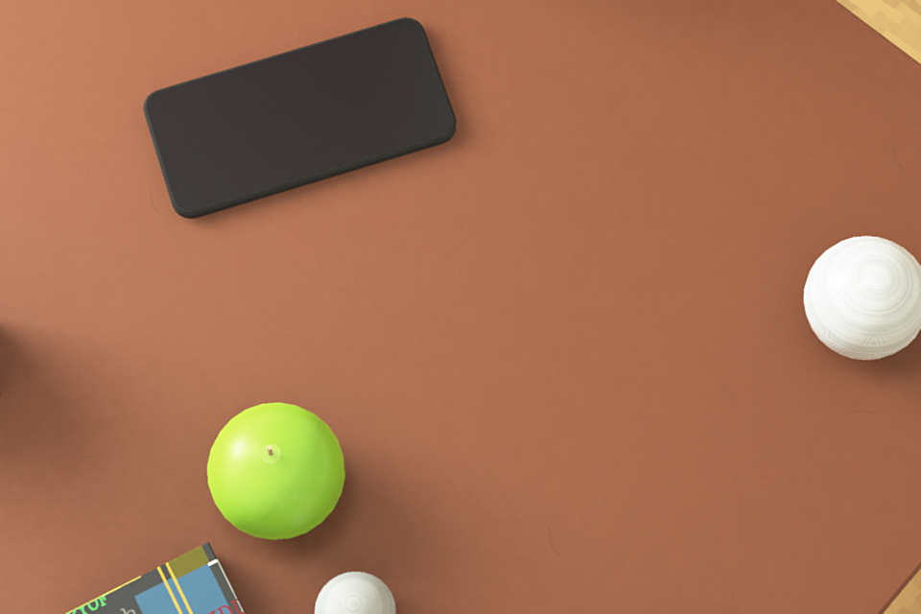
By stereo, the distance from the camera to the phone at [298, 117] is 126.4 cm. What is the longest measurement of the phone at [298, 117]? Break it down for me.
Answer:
Depth: about 126.4 cm, as given
Edges: (159, 159), (440, 74)
Apparent size = sqrt((440 - 159)^2 + (159 - 74)^2) = 294 px
Focal length: about 2240 px
Actual size = depth * apparent size / focal length = 126.4 * 294 / 2240 = 16.6 cm
